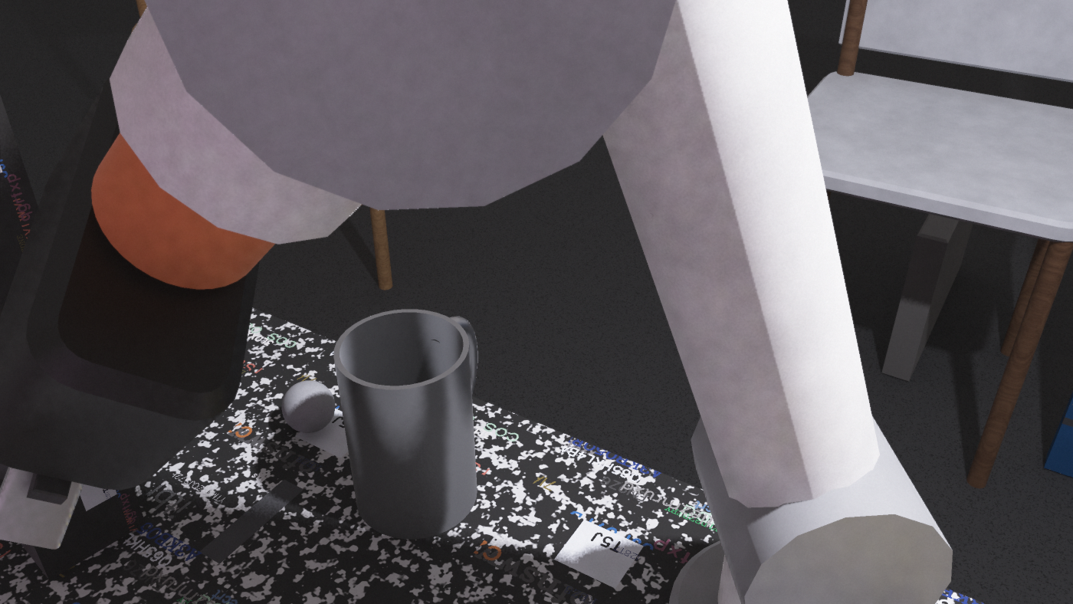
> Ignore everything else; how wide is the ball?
~3.1 centimeters
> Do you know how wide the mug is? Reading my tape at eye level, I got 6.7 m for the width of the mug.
About 6.7 centimeters, going by the photo. Is 6.7 m a typo?
